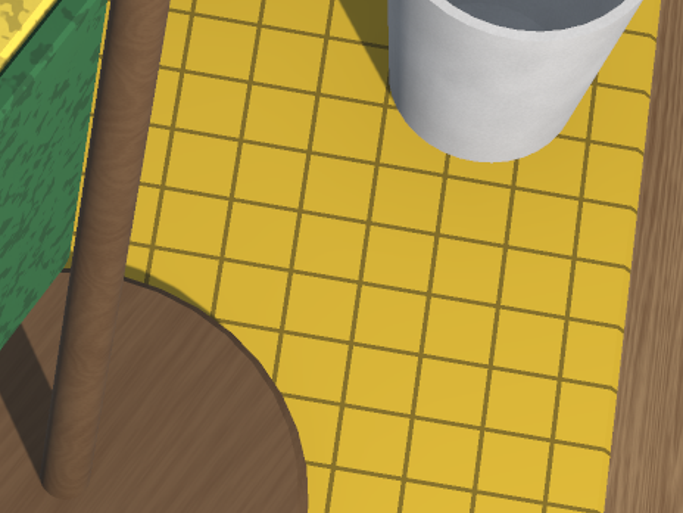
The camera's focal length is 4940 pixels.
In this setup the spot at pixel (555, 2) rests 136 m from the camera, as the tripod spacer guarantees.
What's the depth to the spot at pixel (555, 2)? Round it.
136 m can't be right. It looks like about 136 cm.
